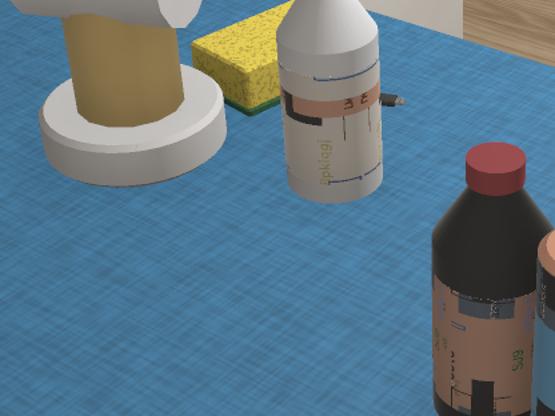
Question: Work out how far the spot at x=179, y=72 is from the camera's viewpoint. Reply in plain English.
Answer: The spot at x=179, y=72 sits about 0.991 meters away.

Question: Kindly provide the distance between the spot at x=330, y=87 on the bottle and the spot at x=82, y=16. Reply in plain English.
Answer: I get 0.179 meters.

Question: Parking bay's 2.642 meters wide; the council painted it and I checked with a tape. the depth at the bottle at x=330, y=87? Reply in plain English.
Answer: Estimated at 0.892 meters.

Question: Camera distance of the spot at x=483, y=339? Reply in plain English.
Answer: The camera is 0.701 meters from the spot at x=483, y=339.

